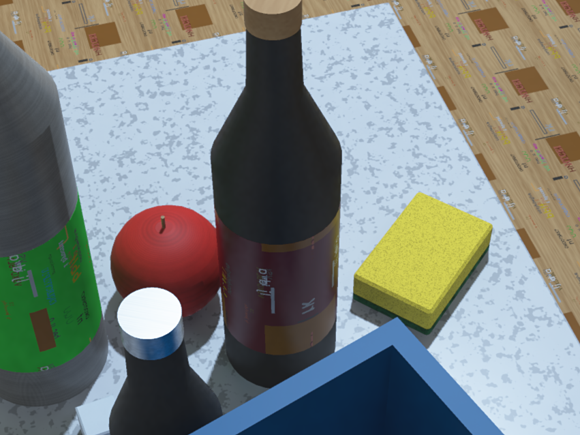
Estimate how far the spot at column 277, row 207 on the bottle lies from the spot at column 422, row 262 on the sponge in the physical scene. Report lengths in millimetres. I'd say 202 mm.
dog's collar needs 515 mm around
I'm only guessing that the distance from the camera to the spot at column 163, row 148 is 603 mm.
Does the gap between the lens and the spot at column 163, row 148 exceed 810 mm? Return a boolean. True
